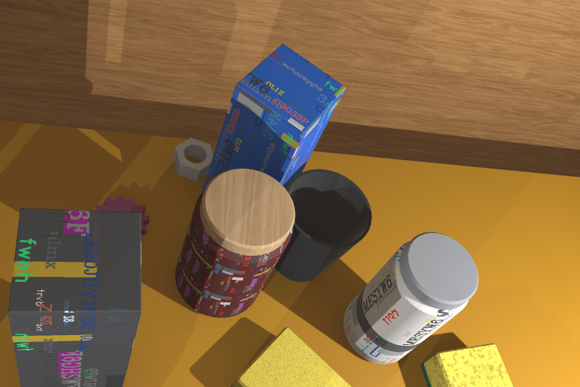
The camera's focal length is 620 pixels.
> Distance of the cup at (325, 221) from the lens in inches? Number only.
25.7
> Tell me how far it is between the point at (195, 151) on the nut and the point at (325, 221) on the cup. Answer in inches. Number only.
6.5
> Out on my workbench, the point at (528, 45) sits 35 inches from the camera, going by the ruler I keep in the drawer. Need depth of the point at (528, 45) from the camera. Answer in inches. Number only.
35
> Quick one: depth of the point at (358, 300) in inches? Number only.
24
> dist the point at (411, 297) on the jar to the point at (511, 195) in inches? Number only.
14.1
